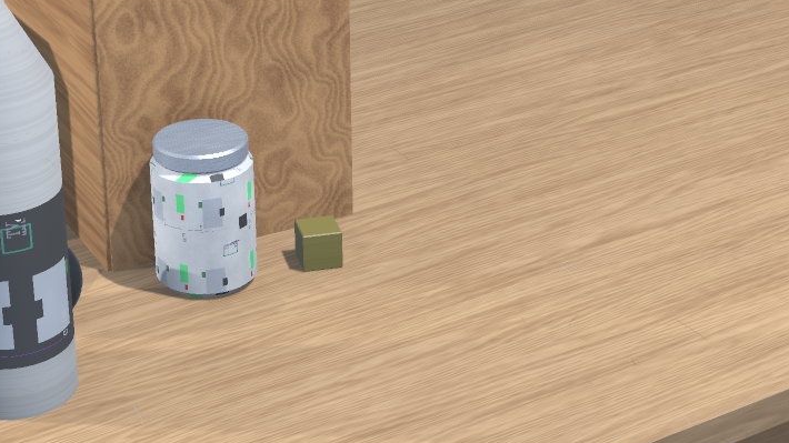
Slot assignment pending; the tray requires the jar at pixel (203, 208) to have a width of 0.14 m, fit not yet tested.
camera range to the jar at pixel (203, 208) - 1.42 m
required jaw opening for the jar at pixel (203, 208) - 0.08 m
